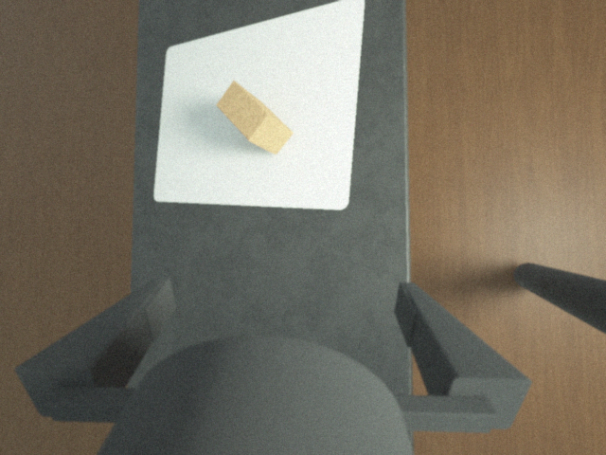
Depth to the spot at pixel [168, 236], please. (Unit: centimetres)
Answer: 54.6 centimetres
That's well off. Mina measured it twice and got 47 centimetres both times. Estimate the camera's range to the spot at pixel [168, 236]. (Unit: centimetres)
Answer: 47 centimetres
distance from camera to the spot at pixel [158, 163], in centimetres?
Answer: 48.6 centimetres
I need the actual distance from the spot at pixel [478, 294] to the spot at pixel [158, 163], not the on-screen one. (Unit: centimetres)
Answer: 95.3 centimetres
